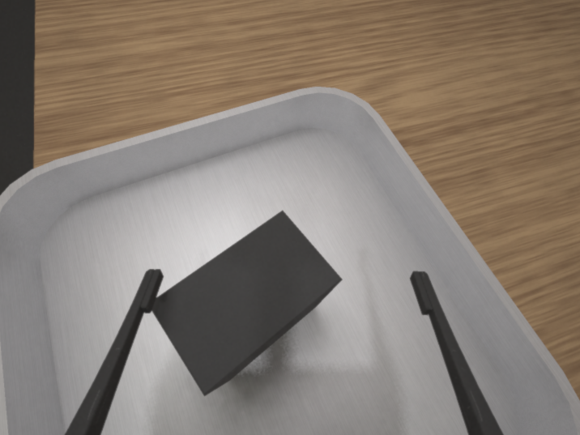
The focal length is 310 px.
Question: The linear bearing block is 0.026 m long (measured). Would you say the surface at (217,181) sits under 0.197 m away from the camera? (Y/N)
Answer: N

